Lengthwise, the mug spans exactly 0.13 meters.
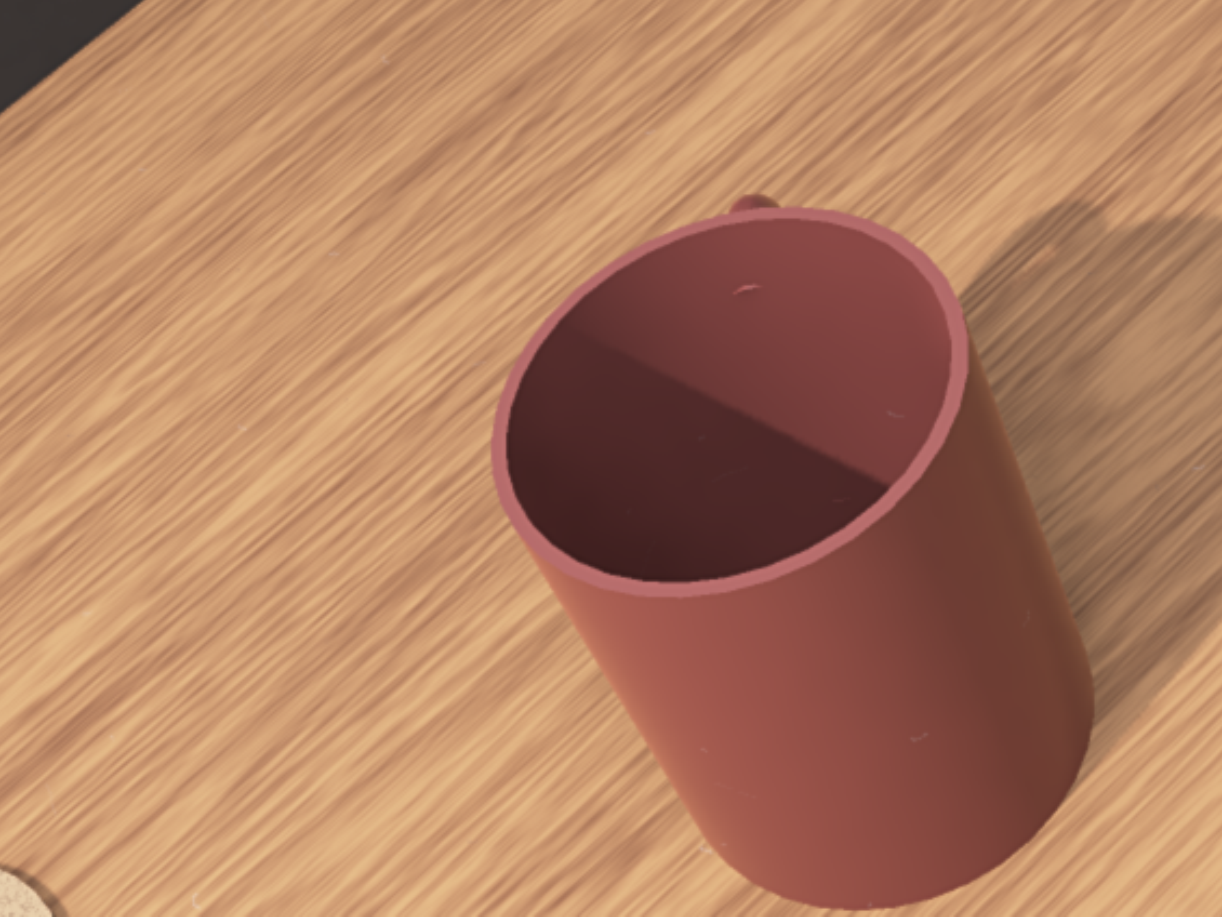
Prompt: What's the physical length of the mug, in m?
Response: The longest visible dimension of the mug is 0.13 meters.

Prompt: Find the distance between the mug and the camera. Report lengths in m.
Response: The mug sits 0.402 meters from the camera.

